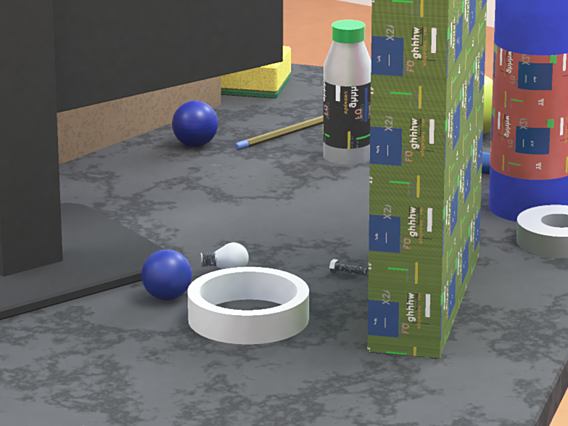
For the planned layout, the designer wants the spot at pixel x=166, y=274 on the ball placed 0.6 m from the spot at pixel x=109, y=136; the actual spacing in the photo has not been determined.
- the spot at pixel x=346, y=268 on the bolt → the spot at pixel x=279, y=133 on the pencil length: 0.33 m
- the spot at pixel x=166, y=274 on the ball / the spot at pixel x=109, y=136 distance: 0.38 m
